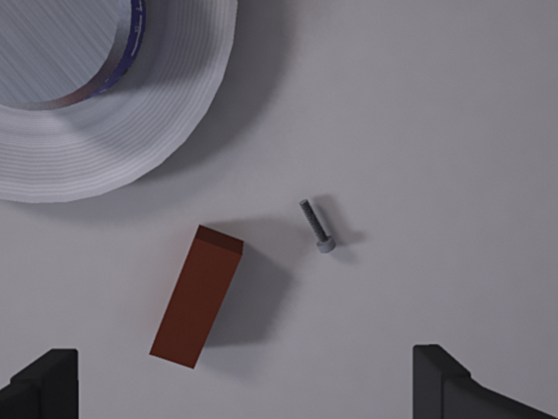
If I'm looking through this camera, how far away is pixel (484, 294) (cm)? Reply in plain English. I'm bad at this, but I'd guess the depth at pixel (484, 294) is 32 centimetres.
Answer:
The camera is 28.9 centimetres from pixel (484, 294).
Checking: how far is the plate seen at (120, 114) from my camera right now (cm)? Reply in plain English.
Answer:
About 24.4 centimetres.
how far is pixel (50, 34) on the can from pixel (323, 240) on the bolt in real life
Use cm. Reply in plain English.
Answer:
It's about 15.5 centimetres.
